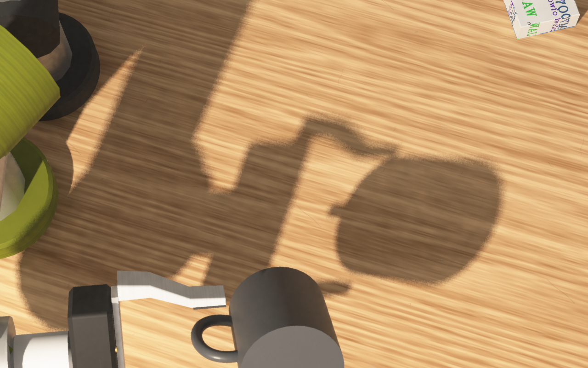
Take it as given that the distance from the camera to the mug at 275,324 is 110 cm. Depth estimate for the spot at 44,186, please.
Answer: 141.5 cm
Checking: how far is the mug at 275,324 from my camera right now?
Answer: 110 cm
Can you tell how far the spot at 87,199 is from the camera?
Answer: 145 cm
